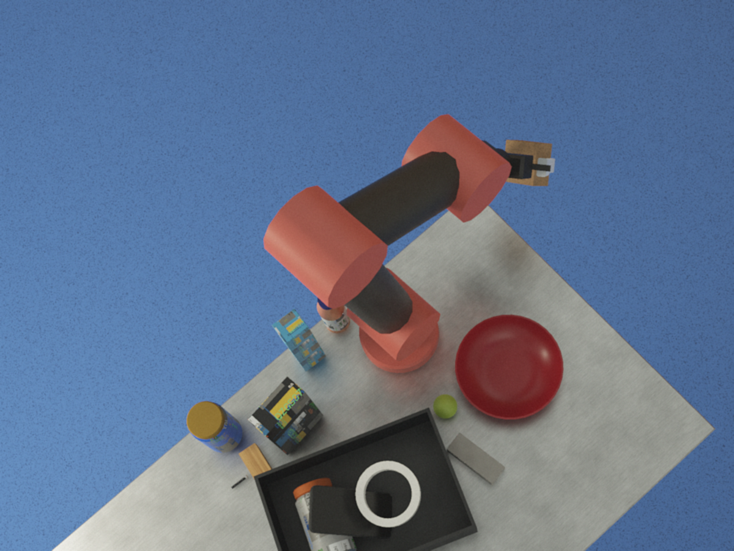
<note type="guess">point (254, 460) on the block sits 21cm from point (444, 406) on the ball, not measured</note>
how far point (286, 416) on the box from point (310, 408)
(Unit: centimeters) 8
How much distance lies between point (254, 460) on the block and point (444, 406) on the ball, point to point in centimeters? 33
